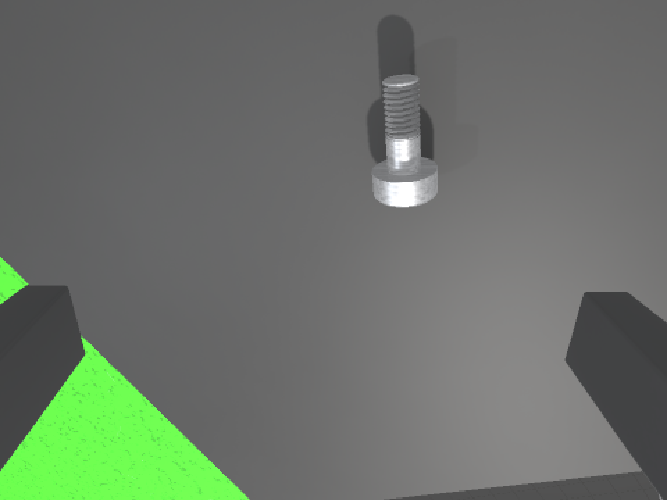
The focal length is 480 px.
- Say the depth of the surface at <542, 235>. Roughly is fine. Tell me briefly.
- Roughly 18 centimeters.
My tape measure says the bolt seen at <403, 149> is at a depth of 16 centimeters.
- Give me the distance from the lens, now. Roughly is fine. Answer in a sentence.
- It's 16 centimeters away.
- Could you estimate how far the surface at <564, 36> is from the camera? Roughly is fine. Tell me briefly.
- Depth: 15 centimeters.
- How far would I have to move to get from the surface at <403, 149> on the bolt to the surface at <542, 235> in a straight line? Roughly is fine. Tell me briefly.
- Straight line: 7 centimeters.
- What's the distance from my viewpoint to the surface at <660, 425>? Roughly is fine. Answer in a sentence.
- The camera is 7 centimeters from the surface at <660, 425>.
